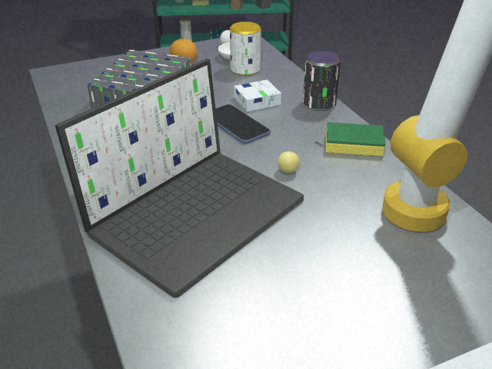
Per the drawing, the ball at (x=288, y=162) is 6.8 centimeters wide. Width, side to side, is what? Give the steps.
Physical size = 6.8 cm (your figure)
No estimate is needed, so the answer is 6.8 cm.
